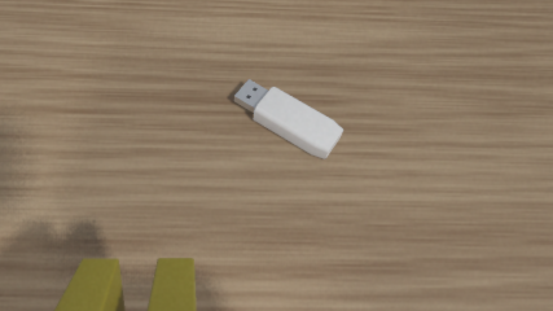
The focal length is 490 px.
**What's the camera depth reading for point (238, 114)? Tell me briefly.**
About 0.226 meters from the camera.

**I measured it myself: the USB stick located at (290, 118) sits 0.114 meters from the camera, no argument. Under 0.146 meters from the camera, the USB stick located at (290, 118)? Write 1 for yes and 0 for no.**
1

